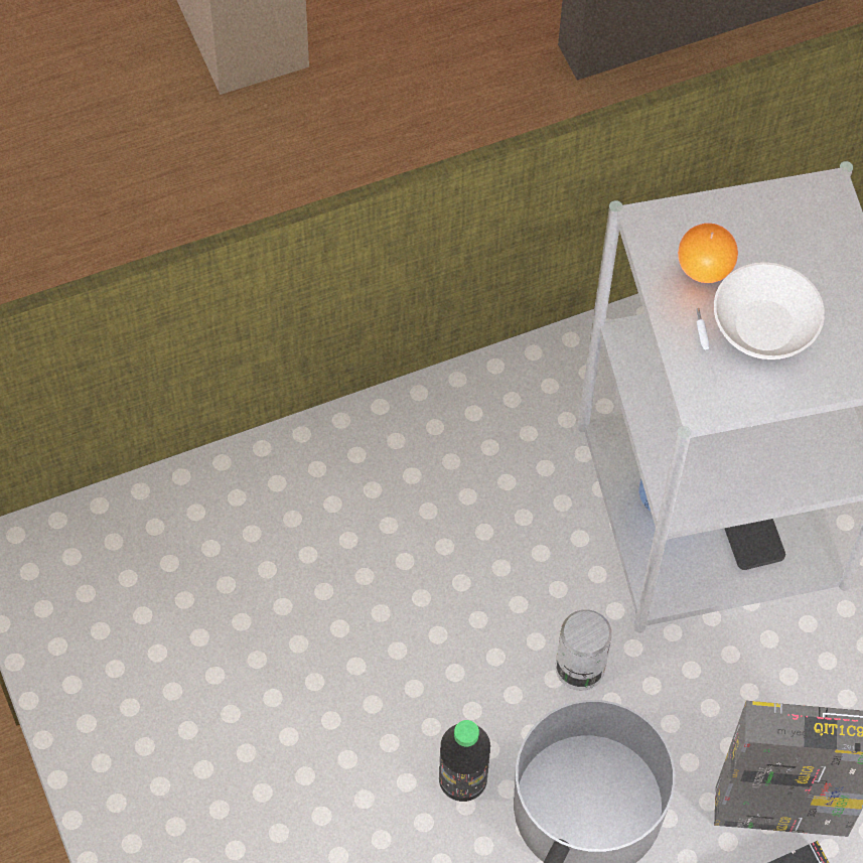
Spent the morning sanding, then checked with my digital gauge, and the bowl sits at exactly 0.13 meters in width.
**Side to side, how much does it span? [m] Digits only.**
0.13

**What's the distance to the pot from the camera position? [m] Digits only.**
3.15

